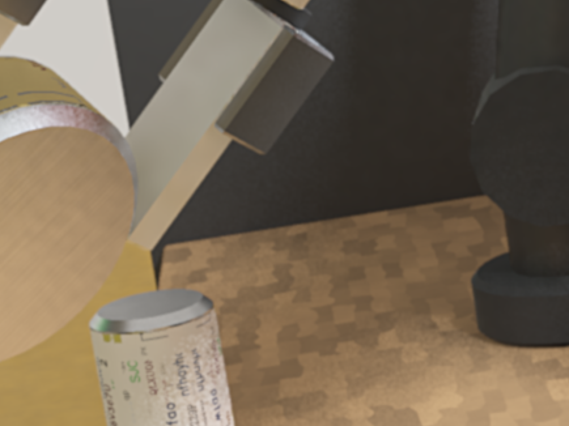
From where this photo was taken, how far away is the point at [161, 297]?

41.4 inches.

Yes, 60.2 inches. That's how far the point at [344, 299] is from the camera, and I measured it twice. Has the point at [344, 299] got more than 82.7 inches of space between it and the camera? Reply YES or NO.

NO.

